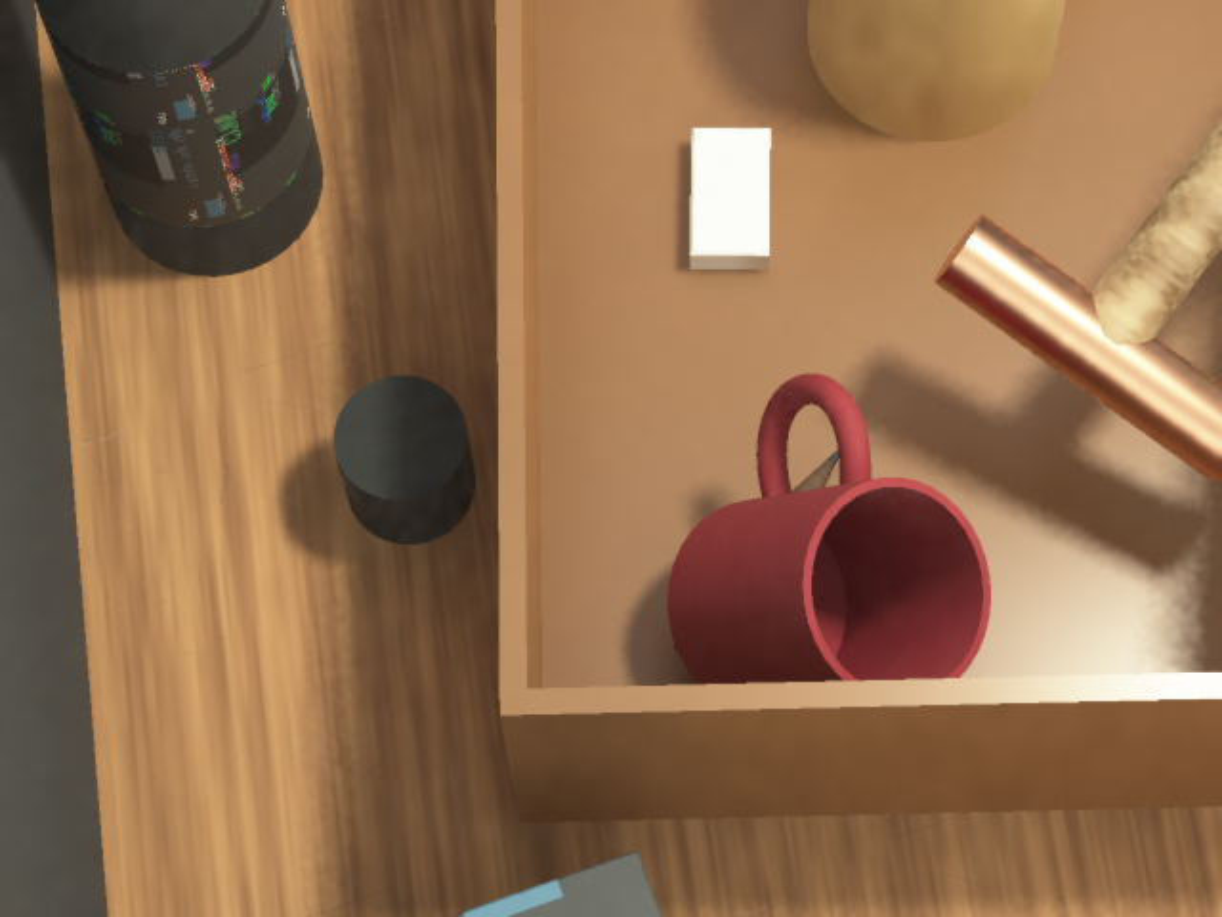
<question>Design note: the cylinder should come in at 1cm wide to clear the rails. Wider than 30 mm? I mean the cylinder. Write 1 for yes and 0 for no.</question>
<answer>1</answer>
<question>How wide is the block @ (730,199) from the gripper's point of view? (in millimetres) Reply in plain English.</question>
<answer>My estimate is 27 mm.</answer>
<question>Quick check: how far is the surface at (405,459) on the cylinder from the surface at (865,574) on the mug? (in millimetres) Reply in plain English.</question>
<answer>roughly 156 mm</answer>
